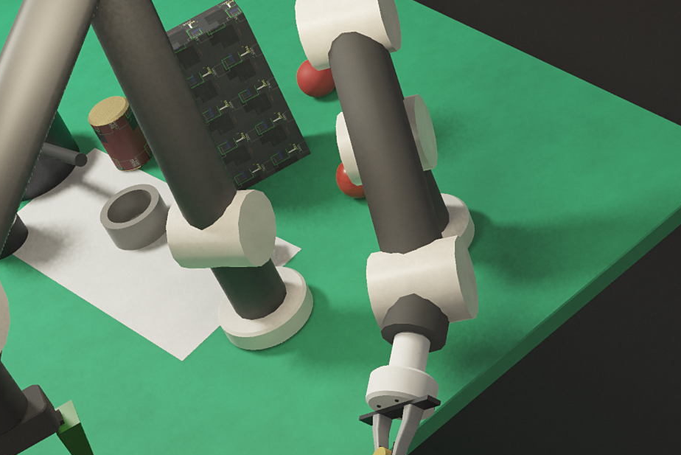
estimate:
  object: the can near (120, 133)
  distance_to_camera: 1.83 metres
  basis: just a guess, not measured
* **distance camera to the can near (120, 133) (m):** 2.34
